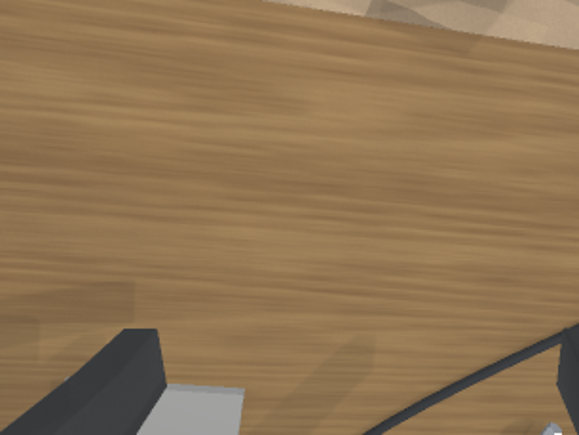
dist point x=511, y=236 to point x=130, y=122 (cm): 14
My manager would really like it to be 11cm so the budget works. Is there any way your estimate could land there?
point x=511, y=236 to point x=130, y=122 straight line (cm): 14
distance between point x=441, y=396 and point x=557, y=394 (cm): 6
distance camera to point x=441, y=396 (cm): 22
